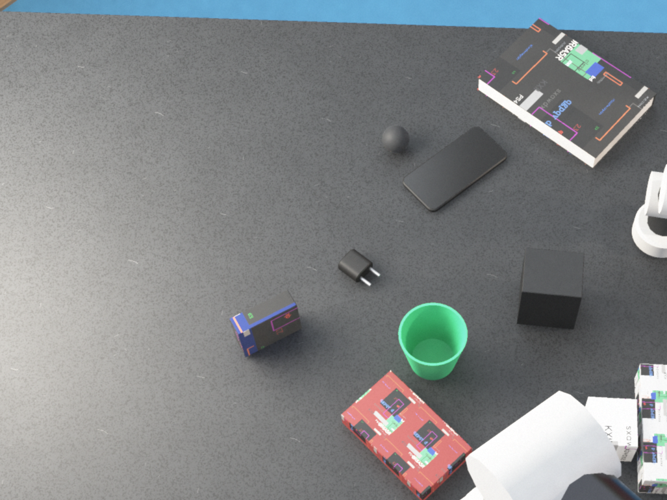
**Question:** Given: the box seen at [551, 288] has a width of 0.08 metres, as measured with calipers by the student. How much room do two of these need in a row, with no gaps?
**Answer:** 0.16 metres.

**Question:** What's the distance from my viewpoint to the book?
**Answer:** About 1.78 metres.

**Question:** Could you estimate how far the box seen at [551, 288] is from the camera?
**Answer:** About 1.56 metres.

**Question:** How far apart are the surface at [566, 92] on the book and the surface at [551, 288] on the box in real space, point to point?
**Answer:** About 0.37 metres.

